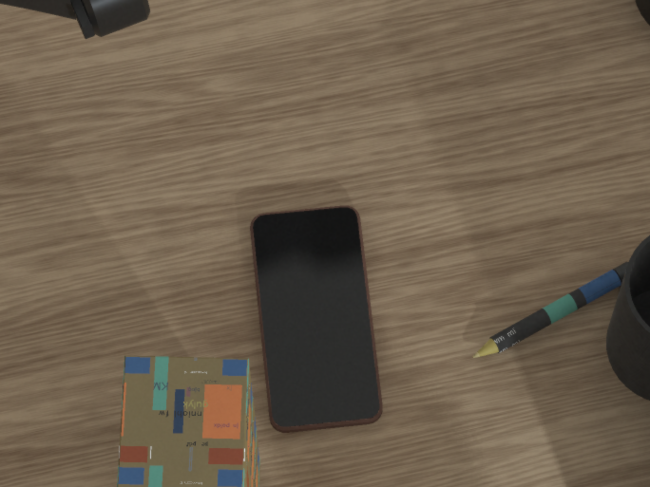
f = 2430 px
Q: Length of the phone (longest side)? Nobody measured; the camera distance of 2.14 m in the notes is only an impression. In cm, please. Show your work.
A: Depth ≈ 158.6 cm
Endpoints: (305, 208), (327, 428)
Span in pixels = √((327 - 305)² + (428 - 208)²) = 221 px
Real span = depth × span in pixels / focal length = 158.6 × 221 / 2430 = 14.4 cm
